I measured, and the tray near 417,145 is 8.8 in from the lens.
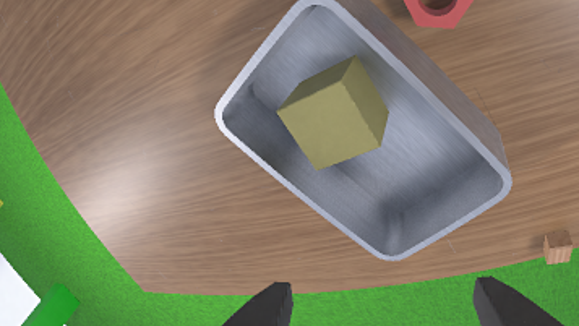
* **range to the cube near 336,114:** 7.3 in
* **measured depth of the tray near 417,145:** 8.8 in
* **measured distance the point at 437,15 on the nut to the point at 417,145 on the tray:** 3.4 in
